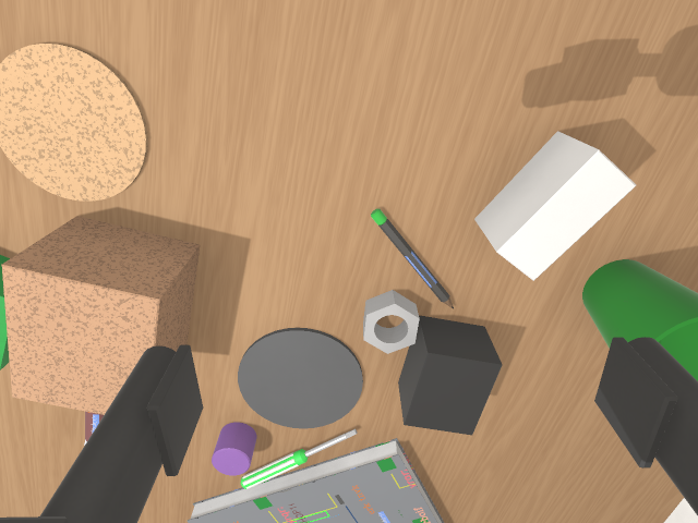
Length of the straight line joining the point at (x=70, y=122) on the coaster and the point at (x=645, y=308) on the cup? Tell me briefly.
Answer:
Straight line: 14.6 inches.
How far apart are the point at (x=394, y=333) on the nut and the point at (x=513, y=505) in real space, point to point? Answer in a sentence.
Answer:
I'd say 9.6 inches.
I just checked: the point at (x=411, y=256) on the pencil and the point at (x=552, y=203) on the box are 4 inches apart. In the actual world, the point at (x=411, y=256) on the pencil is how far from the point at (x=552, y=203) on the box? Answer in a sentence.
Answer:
It comes to 4 inches.
